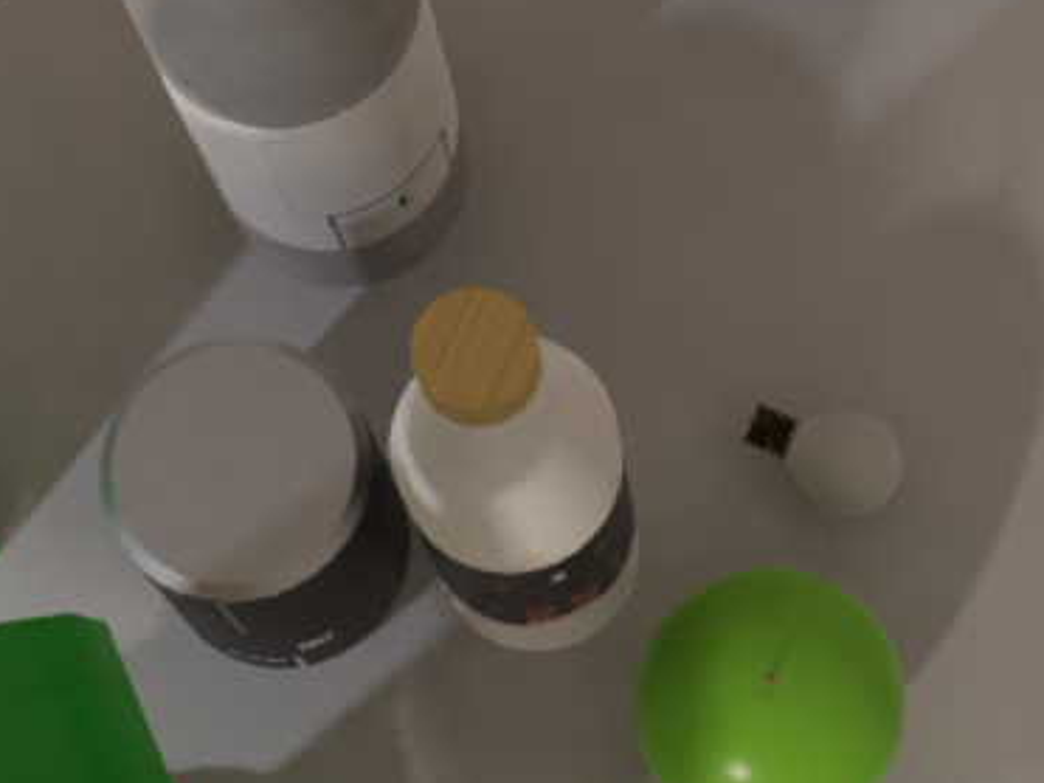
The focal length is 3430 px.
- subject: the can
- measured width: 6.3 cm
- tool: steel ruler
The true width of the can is 6.3 cm.
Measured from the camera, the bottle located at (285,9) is 75.6 cm away.
